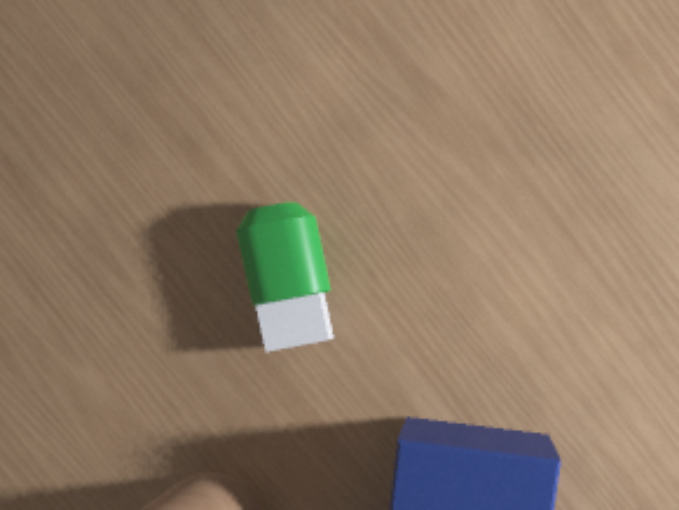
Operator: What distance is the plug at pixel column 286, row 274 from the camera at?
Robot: Approx. 267 mm.
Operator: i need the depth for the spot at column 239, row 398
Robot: Approx. 289 mm.
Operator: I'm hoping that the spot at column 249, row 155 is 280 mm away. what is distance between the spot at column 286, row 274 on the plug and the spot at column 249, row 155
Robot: Approx. 49 mm.
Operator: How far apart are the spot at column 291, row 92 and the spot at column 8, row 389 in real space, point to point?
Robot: Approx. 150 mm.
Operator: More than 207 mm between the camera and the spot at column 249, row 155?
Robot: Yes.
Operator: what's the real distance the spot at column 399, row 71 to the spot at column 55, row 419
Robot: Approx. 178 mm.
